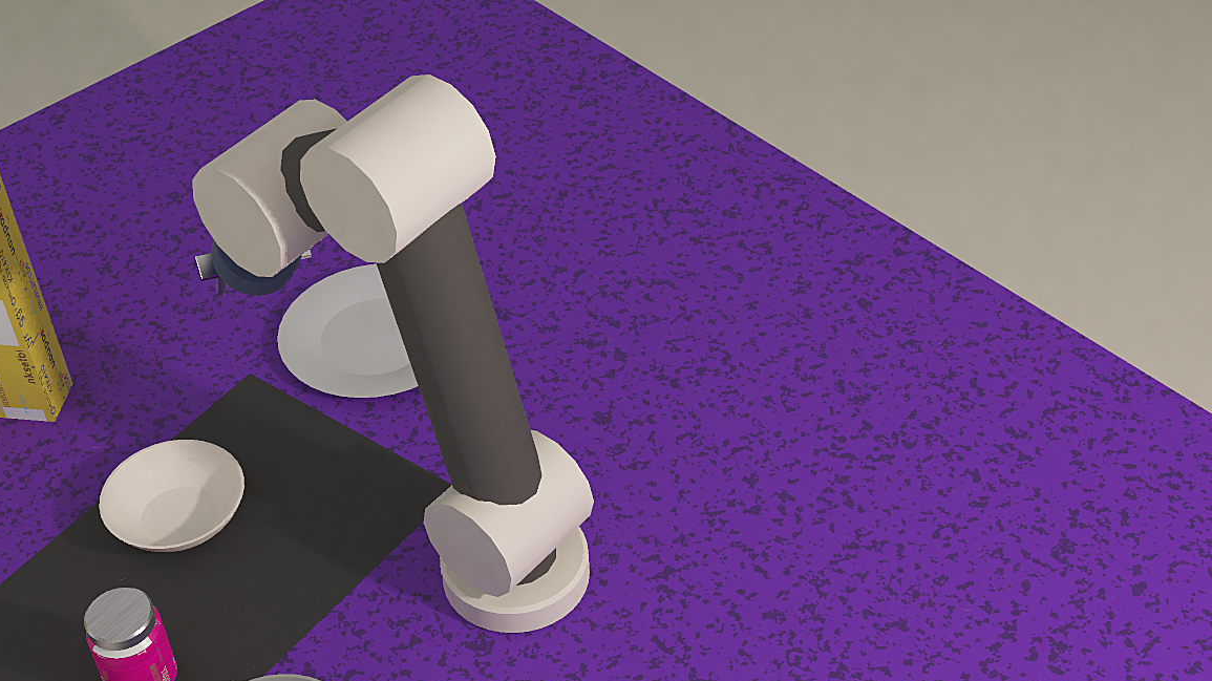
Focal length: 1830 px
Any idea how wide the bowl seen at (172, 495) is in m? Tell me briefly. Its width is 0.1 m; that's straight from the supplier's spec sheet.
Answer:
0.1 meters
